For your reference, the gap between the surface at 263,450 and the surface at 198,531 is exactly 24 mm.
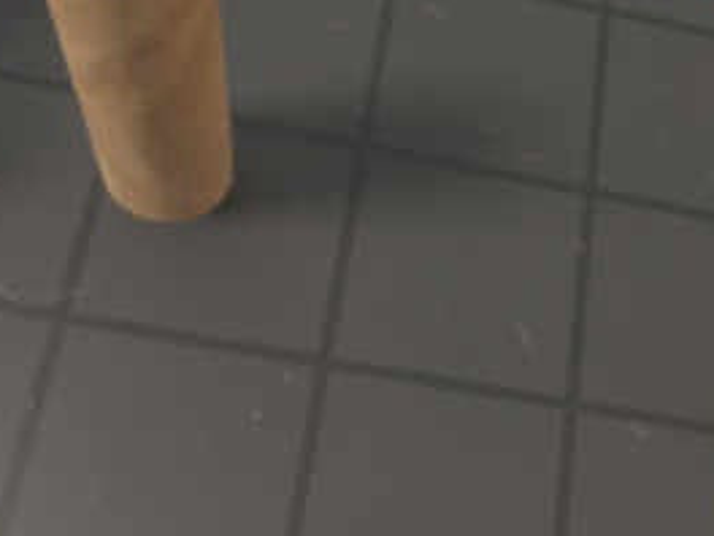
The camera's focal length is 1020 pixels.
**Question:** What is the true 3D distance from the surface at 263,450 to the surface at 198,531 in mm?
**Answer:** I get 24 mm.

